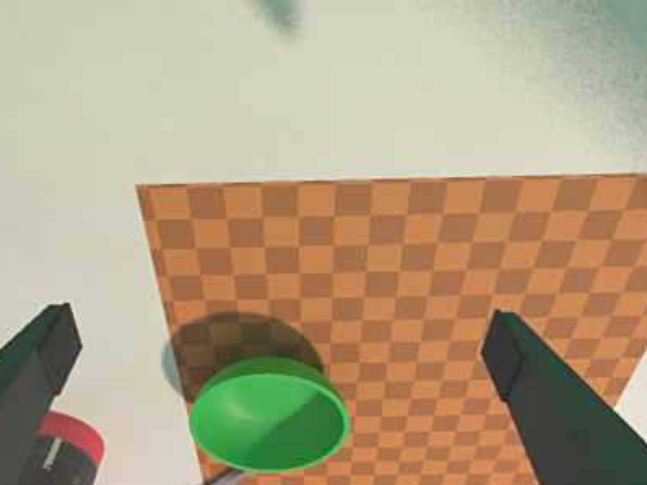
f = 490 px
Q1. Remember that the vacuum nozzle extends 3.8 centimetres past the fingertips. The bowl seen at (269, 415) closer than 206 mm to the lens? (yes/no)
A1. No.

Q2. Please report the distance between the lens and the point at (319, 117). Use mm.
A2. Around 185 mm.

